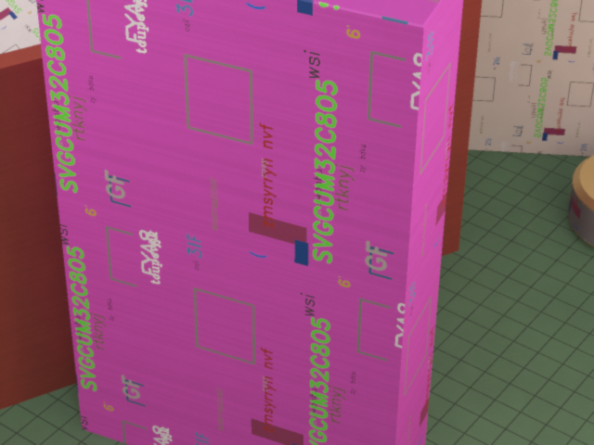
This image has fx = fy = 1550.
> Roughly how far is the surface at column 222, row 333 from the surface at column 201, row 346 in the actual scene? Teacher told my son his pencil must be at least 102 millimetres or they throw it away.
approximately 18 millimetres
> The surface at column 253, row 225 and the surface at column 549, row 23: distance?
approximately 372 millimetres
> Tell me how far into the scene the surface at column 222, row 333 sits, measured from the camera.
approximately 774 millimetres
